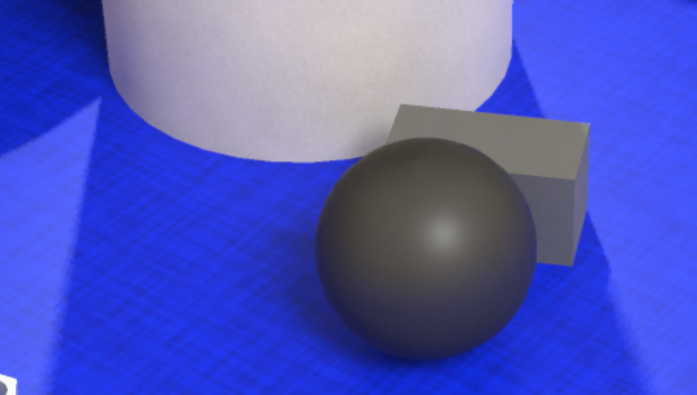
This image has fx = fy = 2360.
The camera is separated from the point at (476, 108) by 49.3 centimetres.
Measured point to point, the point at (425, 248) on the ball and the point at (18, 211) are 10.3 centimetres apart.
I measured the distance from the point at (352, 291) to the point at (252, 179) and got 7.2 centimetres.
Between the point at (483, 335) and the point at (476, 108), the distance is 9 centimetres.
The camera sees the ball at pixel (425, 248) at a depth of 40.2 centimetres.
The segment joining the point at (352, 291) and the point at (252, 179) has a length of 7.2 centimetres.
